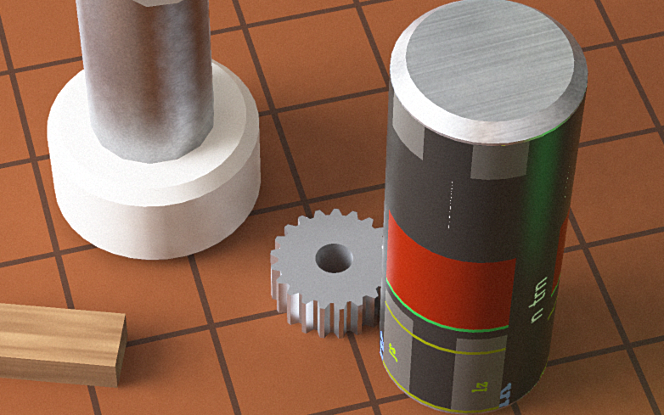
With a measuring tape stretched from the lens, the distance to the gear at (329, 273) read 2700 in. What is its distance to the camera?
That 2700 in doesn't fit this picture. I'd estimate 27.7 in.

